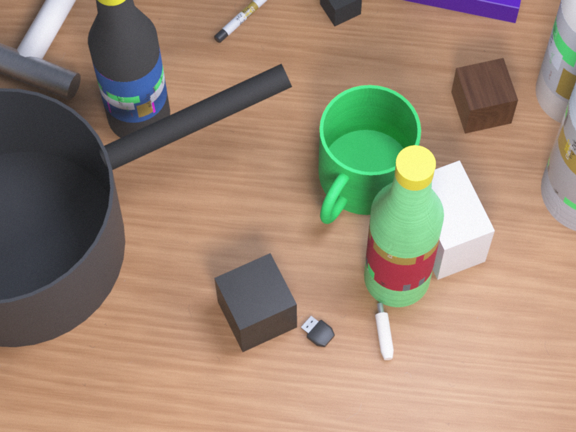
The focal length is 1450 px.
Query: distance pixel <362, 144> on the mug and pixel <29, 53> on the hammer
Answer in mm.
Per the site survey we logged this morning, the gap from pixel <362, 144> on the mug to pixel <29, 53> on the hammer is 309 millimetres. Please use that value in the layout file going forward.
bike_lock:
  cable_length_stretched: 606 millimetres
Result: From what you told me, 309 millimetres.
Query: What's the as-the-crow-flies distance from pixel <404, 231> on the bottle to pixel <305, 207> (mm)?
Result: Straight line: 186 millimetres.
